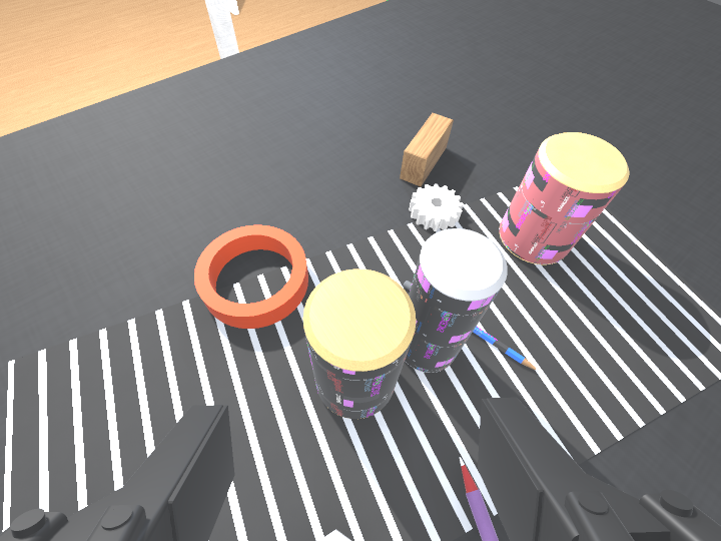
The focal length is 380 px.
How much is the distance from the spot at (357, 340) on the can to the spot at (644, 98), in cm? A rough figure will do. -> 63 cm
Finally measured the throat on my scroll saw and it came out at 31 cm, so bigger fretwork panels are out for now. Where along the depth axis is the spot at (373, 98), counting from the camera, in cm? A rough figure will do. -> 55 cm
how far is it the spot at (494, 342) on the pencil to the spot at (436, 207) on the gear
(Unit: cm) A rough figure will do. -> 15 cm
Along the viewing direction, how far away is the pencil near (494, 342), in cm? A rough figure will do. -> 34 cm
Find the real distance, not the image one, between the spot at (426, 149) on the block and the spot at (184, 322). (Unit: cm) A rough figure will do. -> 30 cm
